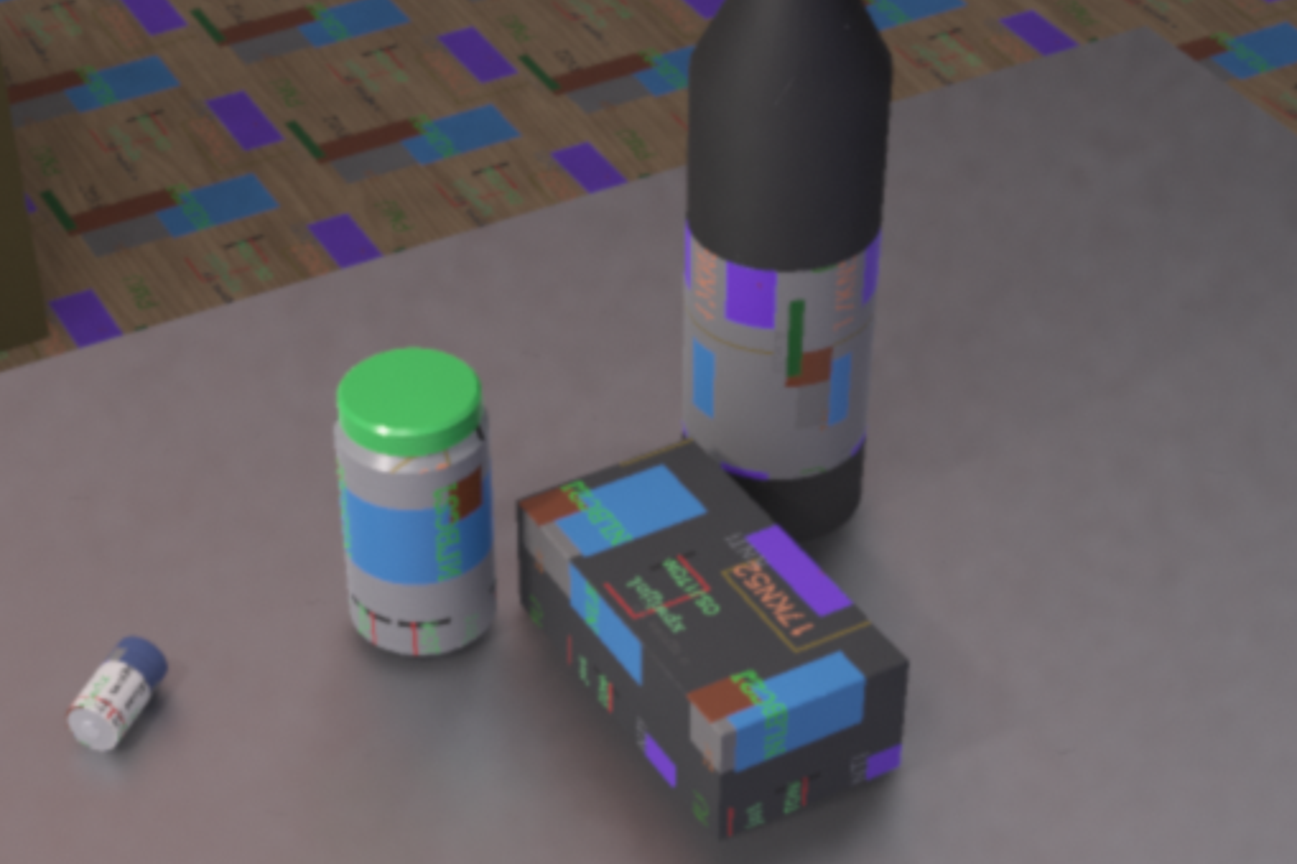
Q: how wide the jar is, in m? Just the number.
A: 0.07
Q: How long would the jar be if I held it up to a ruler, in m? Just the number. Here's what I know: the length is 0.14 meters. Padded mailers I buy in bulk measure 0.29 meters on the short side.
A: 0.14
